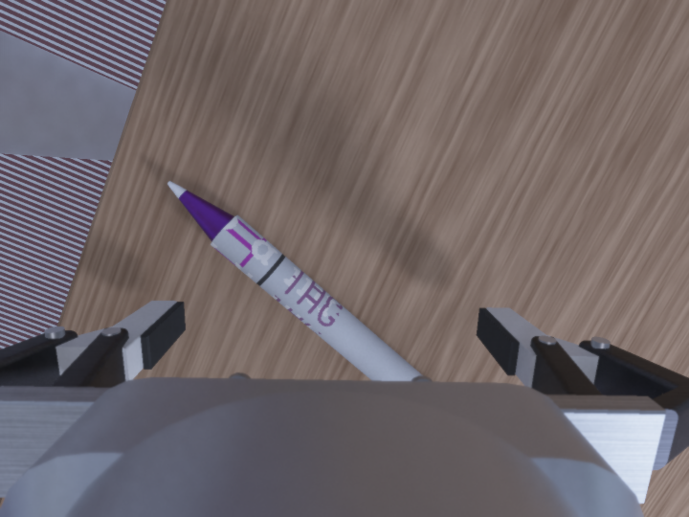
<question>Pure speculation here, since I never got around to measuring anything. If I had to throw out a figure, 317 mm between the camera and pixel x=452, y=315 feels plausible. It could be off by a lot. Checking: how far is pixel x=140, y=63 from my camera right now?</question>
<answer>Looks like 853 mm.</answer>
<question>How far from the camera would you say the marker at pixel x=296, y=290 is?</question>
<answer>Its depth is about 145 mm.</answer>
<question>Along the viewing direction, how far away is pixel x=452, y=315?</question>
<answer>About 164 mm from the camera.</answer>
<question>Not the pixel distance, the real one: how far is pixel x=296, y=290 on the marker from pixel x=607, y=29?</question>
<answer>approx 142 mm</answer>
